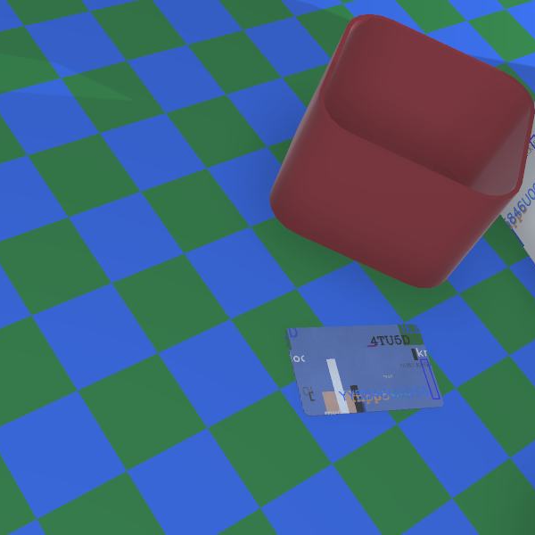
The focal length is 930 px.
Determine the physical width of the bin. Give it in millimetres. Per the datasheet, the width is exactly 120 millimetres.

120 mm.

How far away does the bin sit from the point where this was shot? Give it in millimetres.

Roughly 607 mm.

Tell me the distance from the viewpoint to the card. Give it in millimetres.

Roughly 517 mm.

